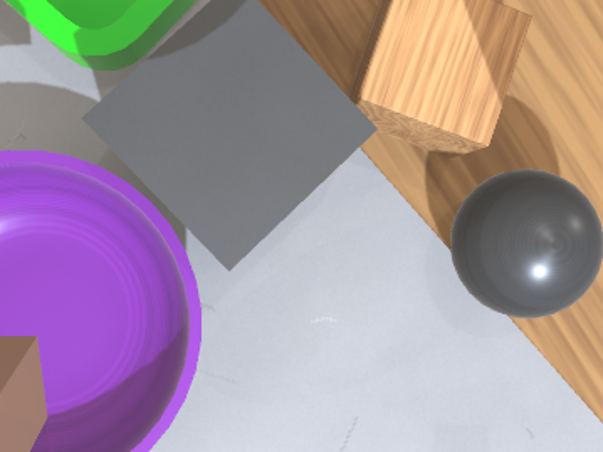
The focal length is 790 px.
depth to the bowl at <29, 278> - 21.3 centimeters
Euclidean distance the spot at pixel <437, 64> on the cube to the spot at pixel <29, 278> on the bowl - 12.1 centimeters
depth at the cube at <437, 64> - 19.3 centimeters
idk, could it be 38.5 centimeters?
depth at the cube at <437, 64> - 19.3 centimeters
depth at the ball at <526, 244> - 19 centimeters
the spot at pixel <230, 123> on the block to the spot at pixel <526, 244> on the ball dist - 7.7 centimeters
